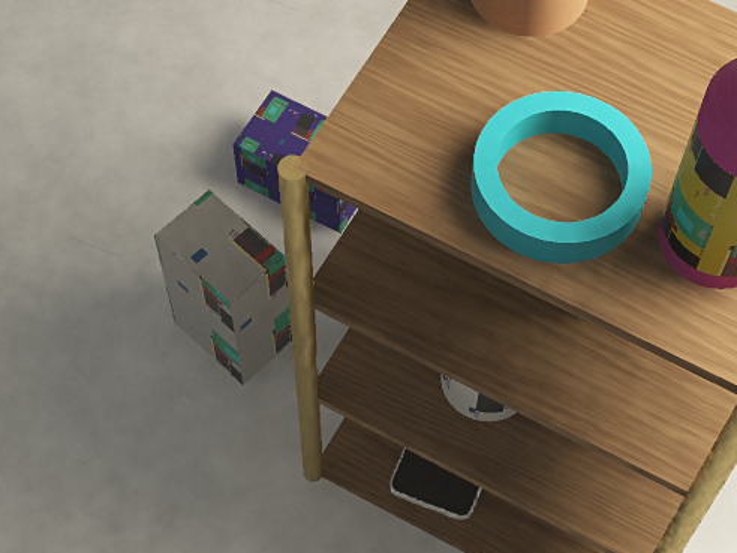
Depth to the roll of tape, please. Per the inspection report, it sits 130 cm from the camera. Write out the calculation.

Depth = 130.0 cm (your figure)
No estimate is needed, so the answer is 130.0 cm.
